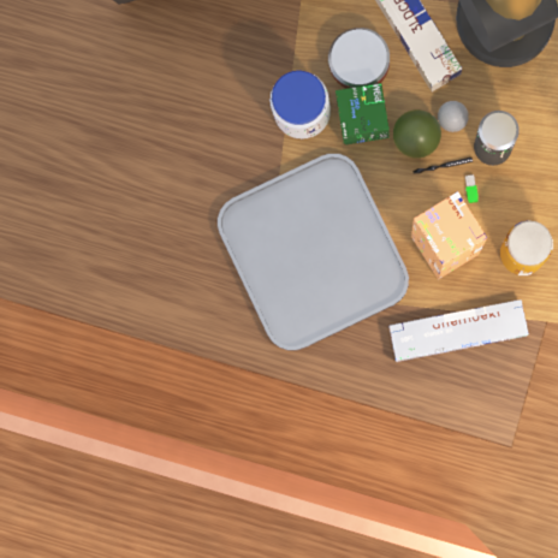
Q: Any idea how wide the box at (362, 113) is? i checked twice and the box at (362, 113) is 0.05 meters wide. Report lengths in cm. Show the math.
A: True size = 5.0 cm (from the question)
So the width is 5.0 cm.
